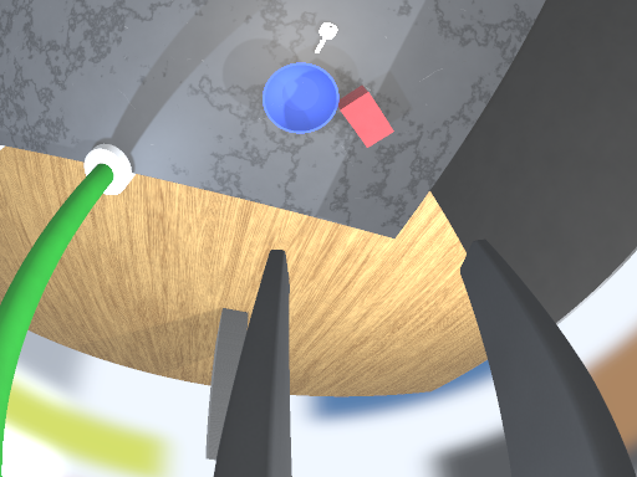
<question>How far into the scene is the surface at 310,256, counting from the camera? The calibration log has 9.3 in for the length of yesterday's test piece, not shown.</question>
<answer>roughly 72.6 in</answer>
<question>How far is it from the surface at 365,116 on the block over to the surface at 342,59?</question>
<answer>roughly 3.2 in</answer>
